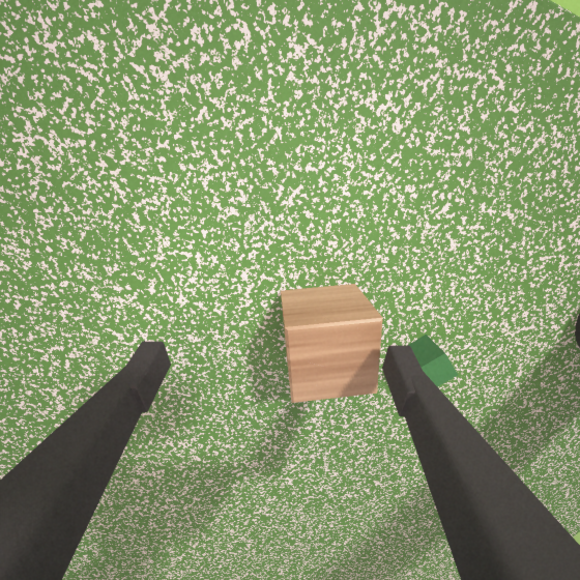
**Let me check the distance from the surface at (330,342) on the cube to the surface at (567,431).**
28.1 cm

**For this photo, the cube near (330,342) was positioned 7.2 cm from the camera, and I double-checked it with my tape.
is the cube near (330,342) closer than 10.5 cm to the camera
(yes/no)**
yes

